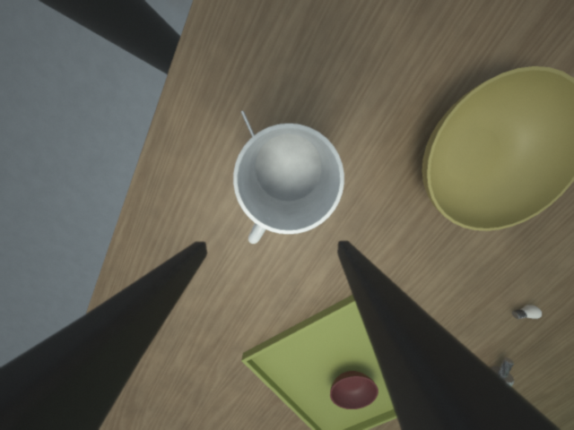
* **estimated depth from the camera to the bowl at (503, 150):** 26 cm
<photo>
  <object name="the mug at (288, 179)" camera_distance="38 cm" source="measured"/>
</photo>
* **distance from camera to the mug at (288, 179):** 38 cm
